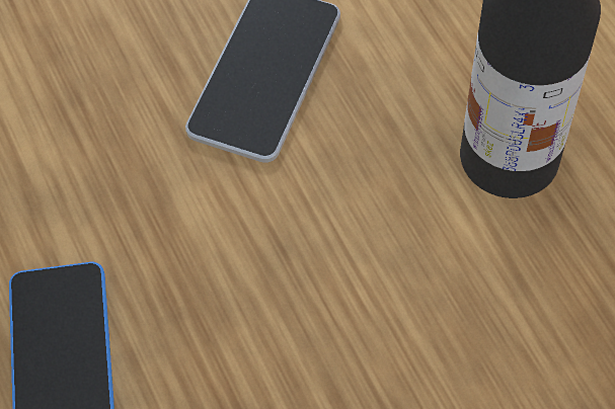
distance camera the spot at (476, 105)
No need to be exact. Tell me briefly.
96 cm, roughly.
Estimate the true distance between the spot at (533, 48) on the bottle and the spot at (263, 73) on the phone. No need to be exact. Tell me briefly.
Just about 28 cm.
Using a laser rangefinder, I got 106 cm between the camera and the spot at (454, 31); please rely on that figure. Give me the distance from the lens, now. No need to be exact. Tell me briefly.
106 cm, as you mentioned.
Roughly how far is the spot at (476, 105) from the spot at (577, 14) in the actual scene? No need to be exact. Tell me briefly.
12 cm
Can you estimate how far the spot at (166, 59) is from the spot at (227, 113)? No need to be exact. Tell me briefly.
Straight line: 7 cm.
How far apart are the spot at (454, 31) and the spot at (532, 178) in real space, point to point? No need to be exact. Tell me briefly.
Straight line: 16 cm.
